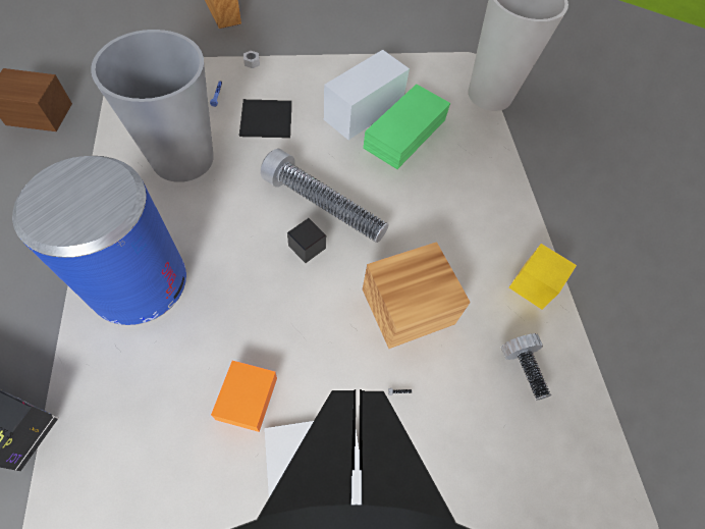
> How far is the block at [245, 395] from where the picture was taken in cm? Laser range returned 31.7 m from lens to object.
I think there's been a mix-up: it looks like 31.7 cm, not 31.7 m.
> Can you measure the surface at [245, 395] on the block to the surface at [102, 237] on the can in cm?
13.5 cm.
